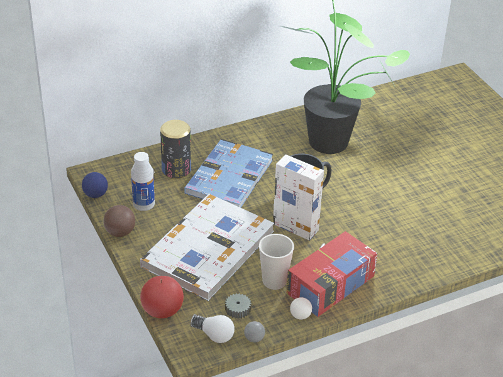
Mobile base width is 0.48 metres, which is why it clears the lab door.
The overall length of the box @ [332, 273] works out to 0.18 metres.
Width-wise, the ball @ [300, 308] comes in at 0.04 metres.
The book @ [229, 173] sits 2.42 metres from the camera.
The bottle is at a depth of 2.29 metres.
